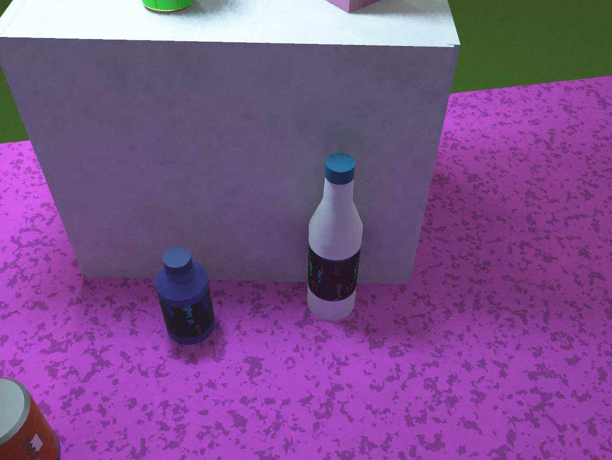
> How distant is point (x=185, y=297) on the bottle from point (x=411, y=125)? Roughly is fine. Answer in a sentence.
I get 30 centimeters.
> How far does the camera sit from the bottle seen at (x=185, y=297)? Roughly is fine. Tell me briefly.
Estimated at 68 centimeters.
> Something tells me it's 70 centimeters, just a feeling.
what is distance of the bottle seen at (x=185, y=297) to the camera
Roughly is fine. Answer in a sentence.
It's about 68 centimeters away.
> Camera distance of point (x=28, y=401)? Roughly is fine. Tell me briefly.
57 centimeters.
